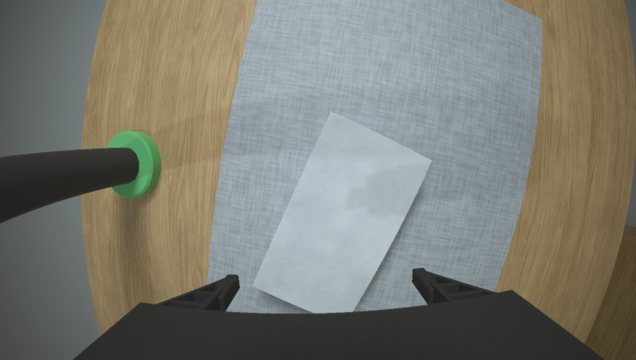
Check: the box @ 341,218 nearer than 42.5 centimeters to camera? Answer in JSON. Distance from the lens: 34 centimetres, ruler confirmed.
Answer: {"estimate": true}
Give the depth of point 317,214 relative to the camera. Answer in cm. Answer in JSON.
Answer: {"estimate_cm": 34.1}
